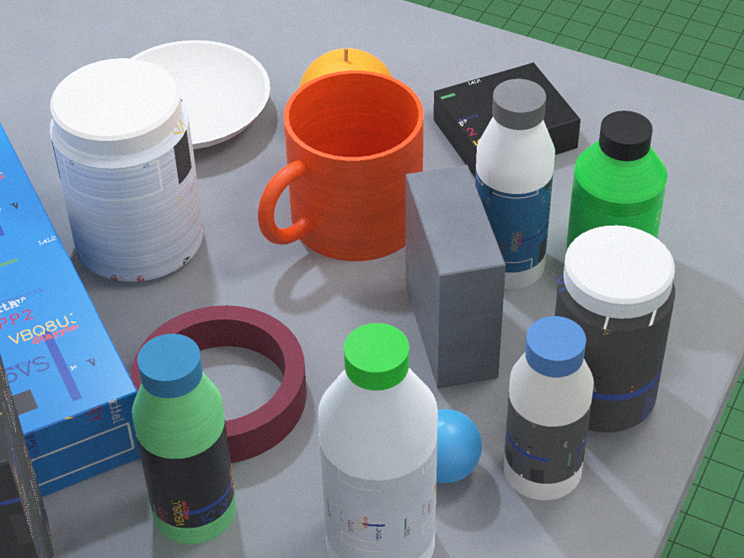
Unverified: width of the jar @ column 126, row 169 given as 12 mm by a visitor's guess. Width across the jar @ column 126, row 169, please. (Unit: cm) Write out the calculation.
Depth ~ 89.0 cm
Opposite edges: (60, 183), (193, 156)
Size in the image = sqrt((193 - 60)**2 + (183 - 156)**2) = 136 px
Focal length ~ 1500 px
Physical size = depth * size in the image / focal length = 89.0 * 136 / 1500 = 8.1 cm
